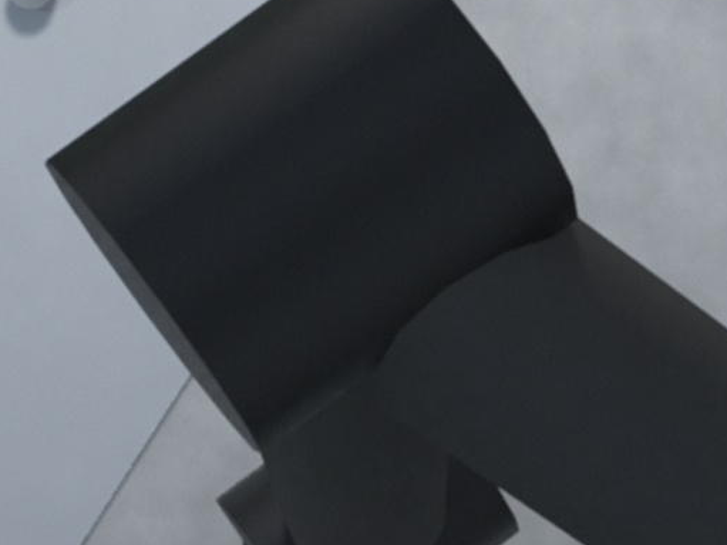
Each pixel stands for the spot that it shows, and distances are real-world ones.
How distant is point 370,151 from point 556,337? ~7.5 cm
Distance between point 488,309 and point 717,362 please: The distance is about 7.2 cm.
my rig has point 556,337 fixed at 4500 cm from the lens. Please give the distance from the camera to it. I think there's been a mix-up: it looks like 70.8 cm, not 4500 cm.
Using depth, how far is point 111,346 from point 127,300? Looks like 2.5 cm.
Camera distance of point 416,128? Looks like 67.3 cm.
